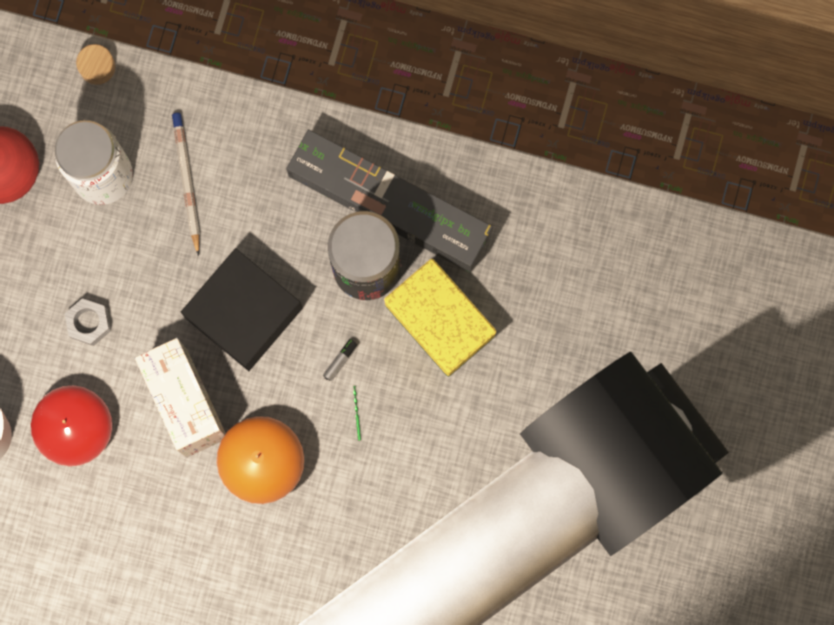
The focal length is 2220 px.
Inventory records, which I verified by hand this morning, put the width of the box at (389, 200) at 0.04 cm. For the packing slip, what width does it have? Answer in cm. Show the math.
0.04 cm can't be right, so I'll go by the picture.
Distance ≈ 212.3 cm
Edges: (381, 215), (400, 178)
Apparent span = sqrt((400 - 381)^2 + (215 - 178)^2) = 42 px
Real span = distance * apparent span / focal length = 212.3 * 42 / 2220 = 4.0 cm
